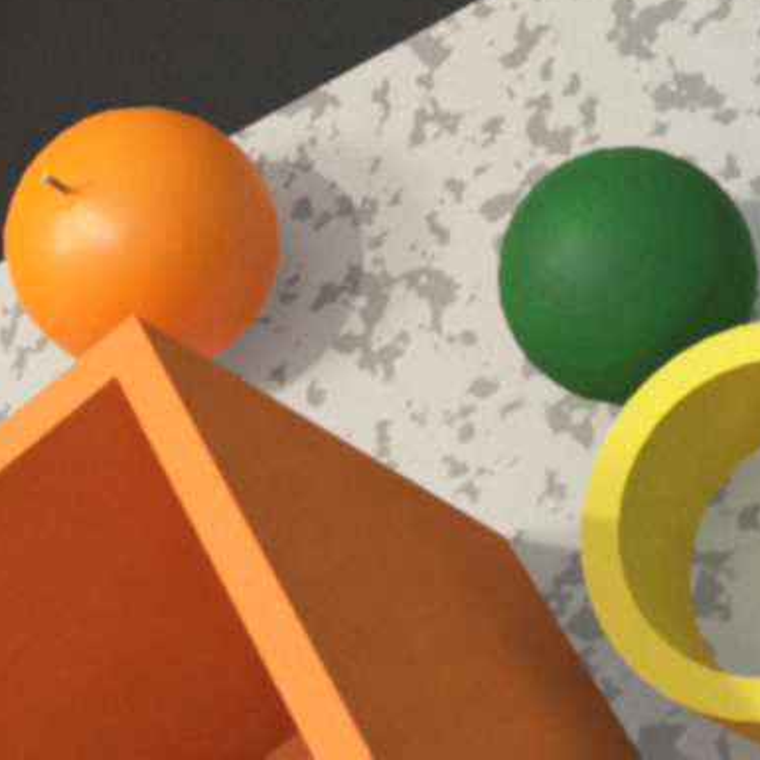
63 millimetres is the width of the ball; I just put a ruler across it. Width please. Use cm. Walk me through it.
Physical span ≈ 6.3 cm (your figure)
There's nothing to calculate: the width is 6.3 cm.
